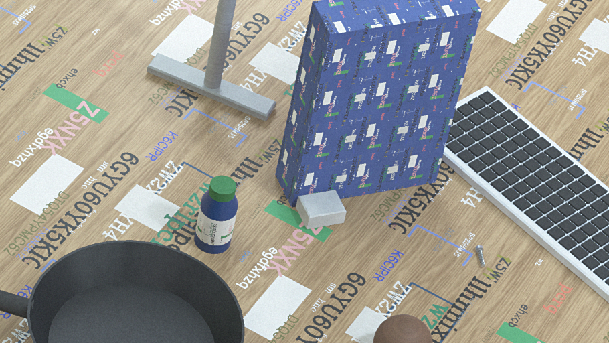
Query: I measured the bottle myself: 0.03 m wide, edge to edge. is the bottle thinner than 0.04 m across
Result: yep
